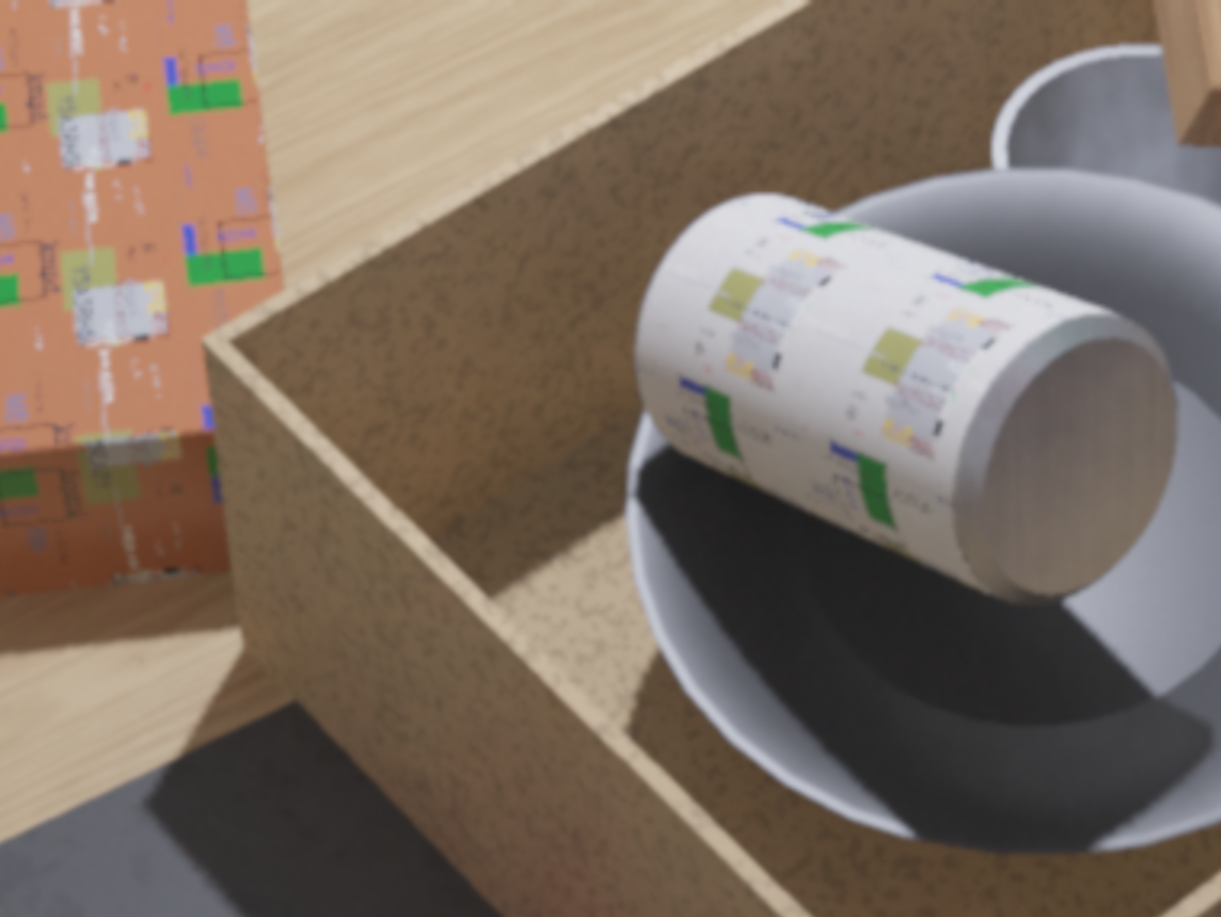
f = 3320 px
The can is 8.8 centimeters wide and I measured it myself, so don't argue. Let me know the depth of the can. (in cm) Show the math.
Actual size = 8.8 cm (given)
Edges: (847, 528), (962, 260)
Size in the image = √((962 - 847)² + (528 - 260)²) = 292 px
Depth = focal length · actual size / size in the image = 3320 · 8.8 / 292 = 100.1 cm
